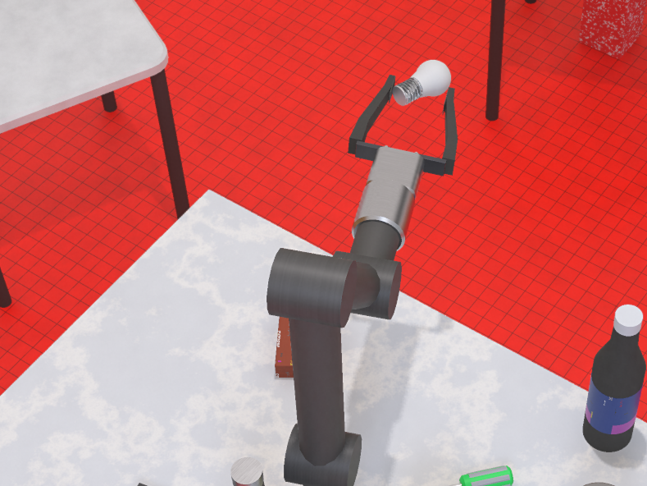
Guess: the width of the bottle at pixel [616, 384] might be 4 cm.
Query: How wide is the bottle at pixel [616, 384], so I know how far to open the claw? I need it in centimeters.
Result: approx. 6cm
